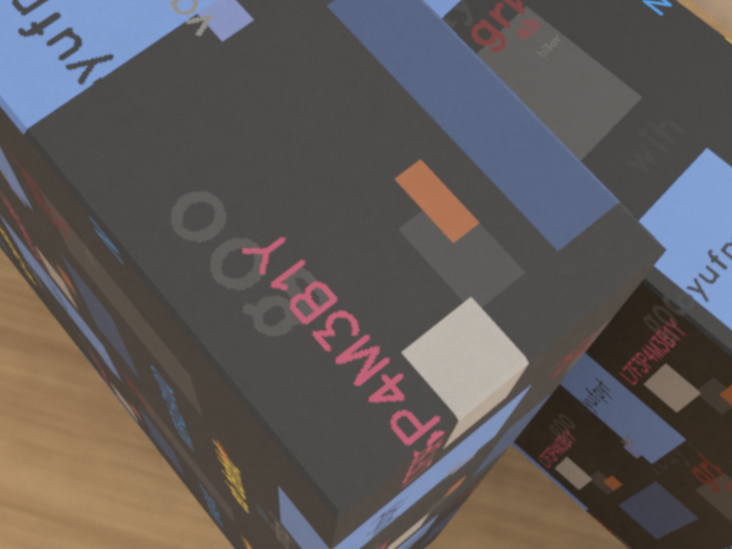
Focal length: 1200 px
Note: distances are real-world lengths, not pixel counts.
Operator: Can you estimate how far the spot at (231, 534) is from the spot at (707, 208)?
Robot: ~17.5 centimeters
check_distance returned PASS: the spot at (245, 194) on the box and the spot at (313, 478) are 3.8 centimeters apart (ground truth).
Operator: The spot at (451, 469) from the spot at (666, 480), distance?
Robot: ~16 centimeters
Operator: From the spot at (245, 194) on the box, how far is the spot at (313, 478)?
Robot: 3.8 centimeters
